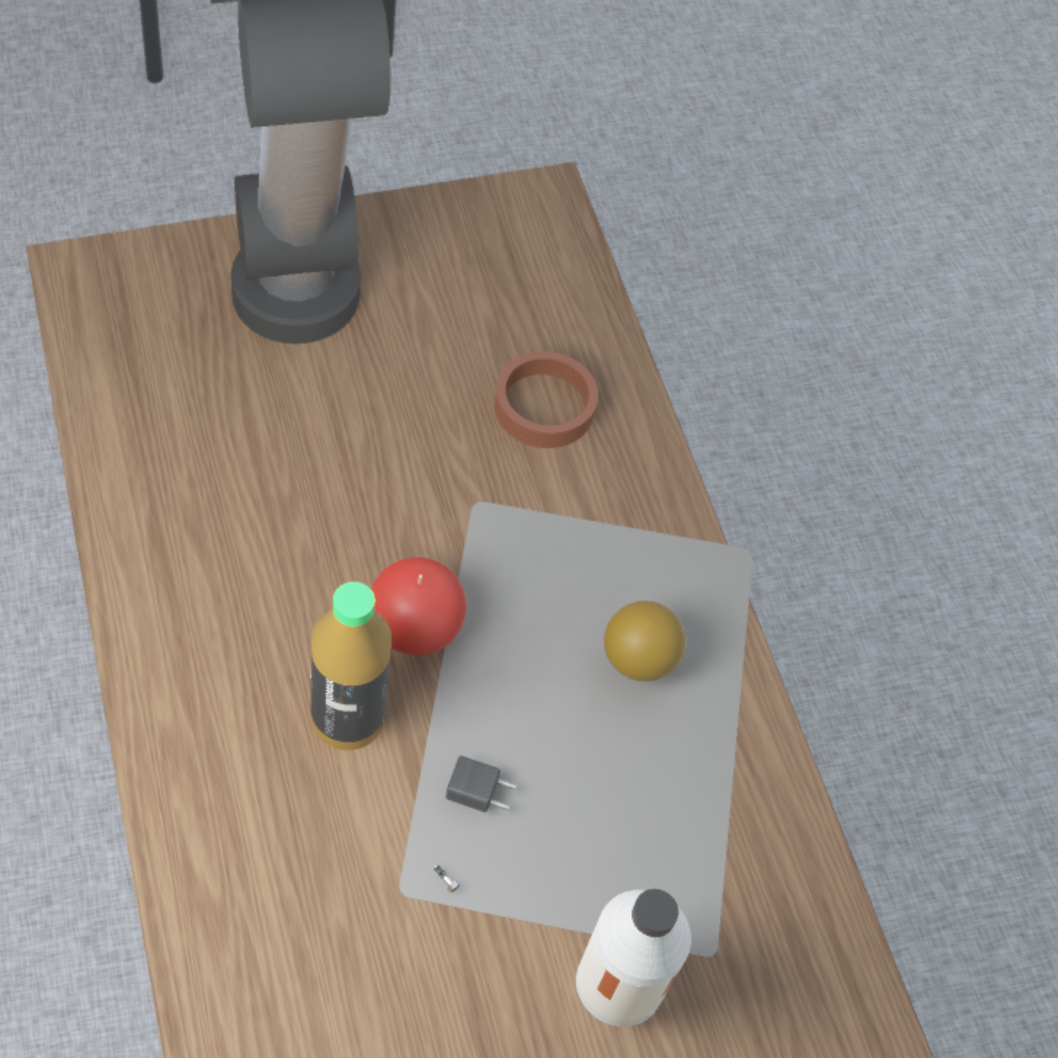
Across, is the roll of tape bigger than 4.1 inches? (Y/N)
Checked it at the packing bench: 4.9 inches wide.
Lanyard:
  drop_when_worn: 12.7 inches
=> Y
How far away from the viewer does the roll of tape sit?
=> around 84.8 inches
